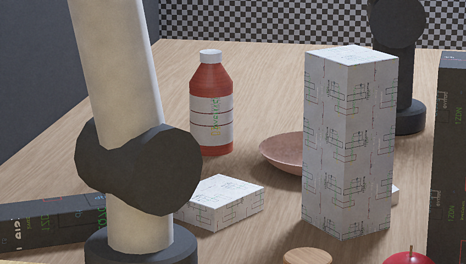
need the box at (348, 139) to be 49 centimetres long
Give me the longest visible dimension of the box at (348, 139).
21.1 centimetres
